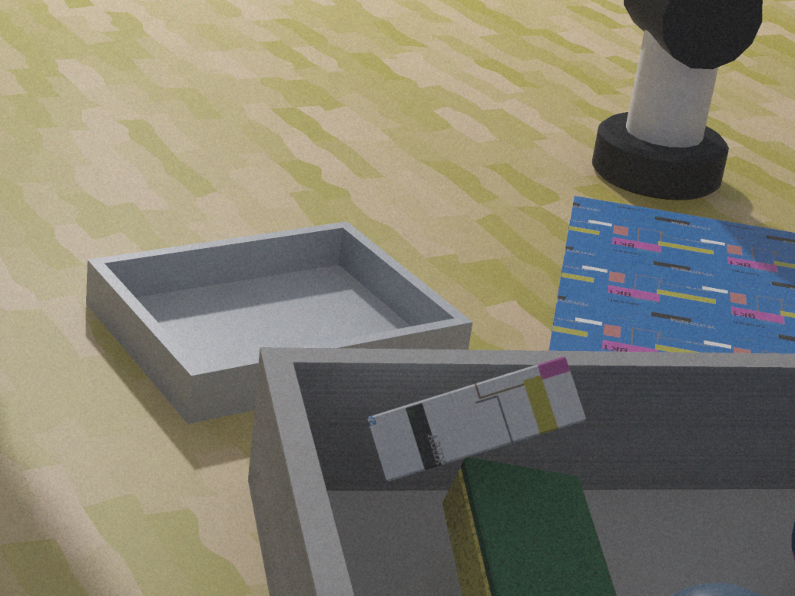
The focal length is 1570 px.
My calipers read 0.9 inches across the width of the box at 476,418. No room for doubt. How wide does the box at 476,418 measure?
0.9 inches
